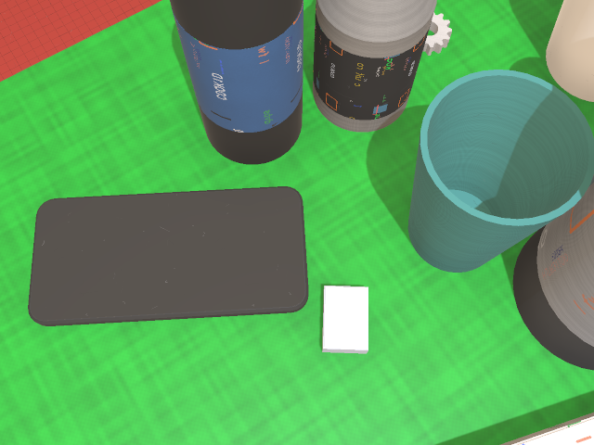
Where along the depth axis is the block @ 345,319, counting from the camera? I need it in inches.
13.7 inches

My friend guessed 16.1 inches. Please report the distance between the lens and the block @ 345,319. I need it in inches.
13.7 inches

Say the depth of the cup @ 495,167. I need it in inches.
13.9 inches

